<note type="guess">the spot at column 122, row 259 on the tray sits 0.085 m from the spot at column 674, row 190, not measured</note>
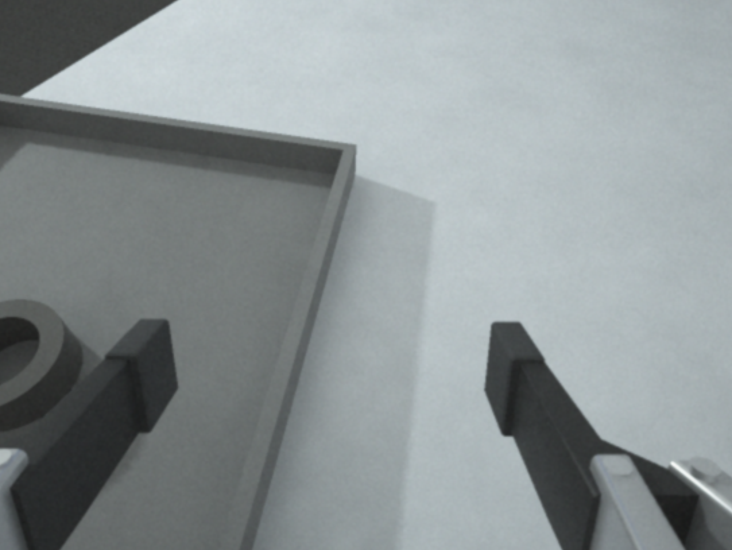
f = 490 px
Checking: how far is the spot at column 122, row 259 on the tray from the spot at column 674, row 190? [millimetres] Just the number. 319
